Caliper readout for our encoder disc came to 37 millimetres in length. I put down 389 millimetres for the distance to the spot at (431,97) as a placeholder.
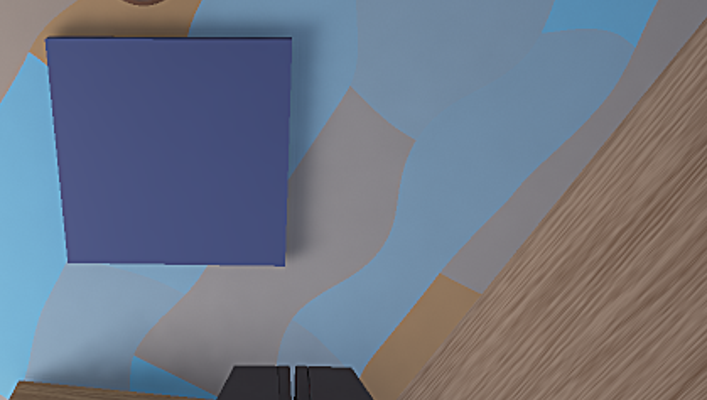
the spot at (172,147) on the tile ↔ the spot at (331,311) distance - 109 millimetres
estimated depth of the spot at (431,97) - 333 millimetres
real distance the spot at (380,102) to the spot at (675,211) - 142 millimetres
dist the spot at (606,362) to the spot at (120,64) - 269 millimetres
